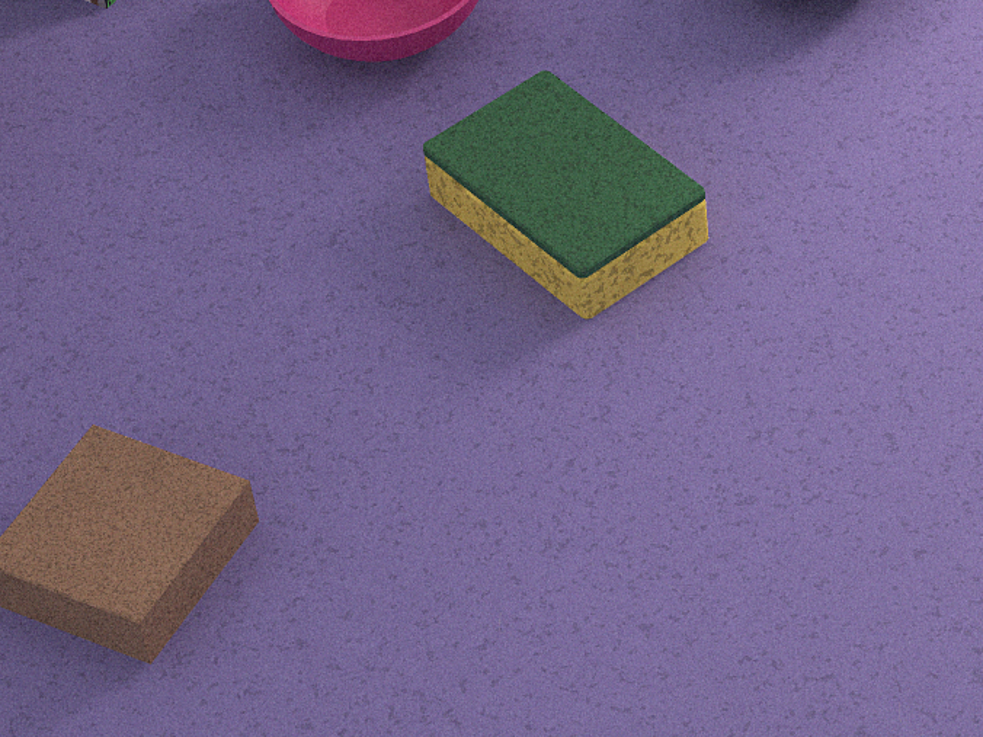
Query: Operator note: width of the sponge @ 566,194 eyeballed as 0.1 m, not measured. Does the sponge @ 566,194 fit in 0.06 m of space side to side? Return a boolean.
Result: False
